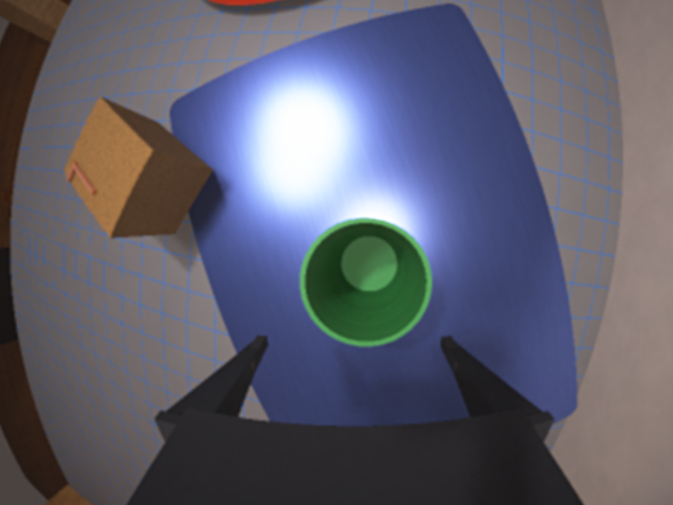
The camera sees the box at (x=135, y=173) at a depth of 18.3cm.
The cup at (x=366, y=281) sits 25.5cm from the camera.
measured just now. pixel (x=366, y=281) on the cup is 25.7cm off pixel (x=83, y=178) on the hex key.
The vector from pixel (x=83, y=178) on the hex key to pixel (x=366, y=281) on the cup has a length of 25.7cm.
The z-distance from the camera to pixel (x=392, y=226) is 16.4cm.
